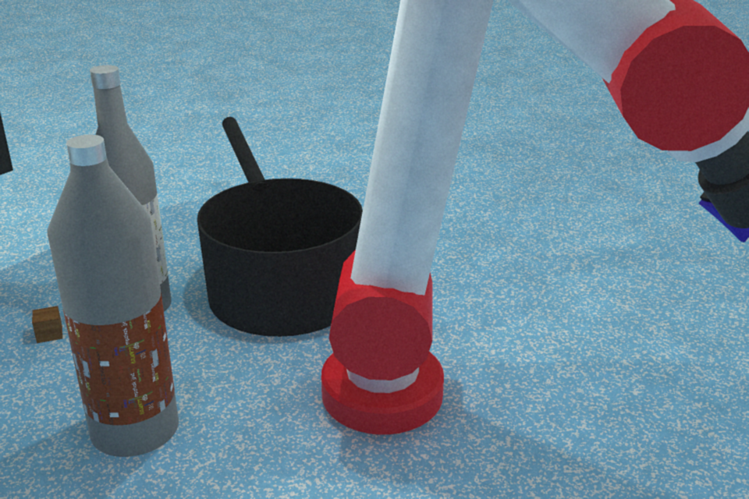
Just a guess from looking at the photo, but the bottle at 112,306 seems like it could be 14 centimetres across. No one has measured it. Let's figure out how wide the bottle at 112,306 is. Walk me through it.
Depth ≈ 76.4 cm
Edges: (62, 305), (159, 284)
Span in pixels = √((159 - 62)² + (305 - 284)²) = 99 px
Focal length ≈ 850 px
True span = depth × span in pixels / focal length = 76.4 × 99 / 850 = 8.9 cm
